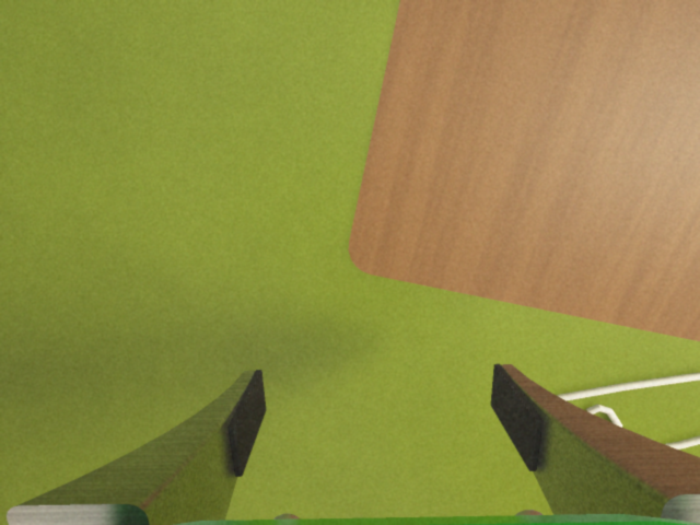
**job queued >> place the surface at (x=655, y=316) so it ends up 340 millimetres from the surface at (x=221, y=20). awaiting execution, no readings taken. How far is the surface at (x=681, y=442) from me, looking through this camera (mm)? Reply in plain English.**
Maybe 166 millimetres.

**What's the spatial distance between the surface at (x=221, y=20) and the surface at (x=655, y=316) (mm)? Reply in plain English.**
206 millimetres or so.

